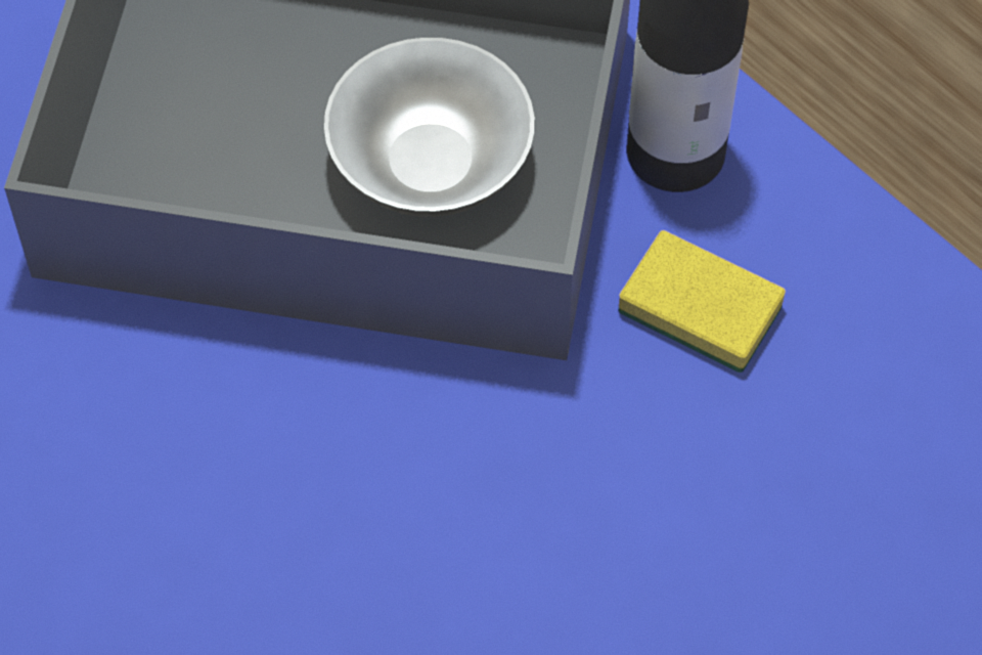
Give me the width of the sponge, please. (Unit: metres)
0.07 m
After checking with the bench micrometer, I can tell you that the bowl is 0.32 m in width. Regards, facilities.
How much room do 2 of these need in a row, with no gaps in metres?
0.64 m
